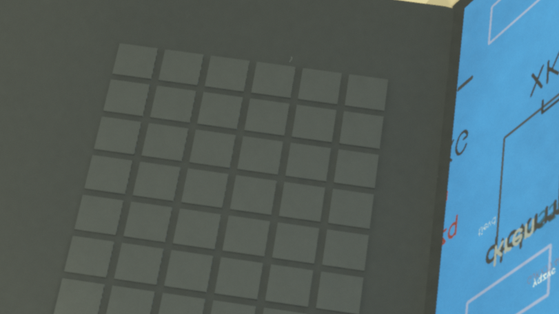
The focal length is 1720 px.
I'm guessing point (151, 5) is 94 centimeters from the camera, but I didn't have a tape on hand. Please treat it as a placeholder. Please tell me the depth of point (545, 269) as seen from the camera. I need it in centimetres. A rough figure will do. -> 57 centimeters.
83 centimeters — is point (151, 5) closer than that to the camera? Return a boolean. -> True
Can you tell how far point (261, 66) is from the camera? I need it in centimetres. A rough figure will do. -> 70 centimeters.
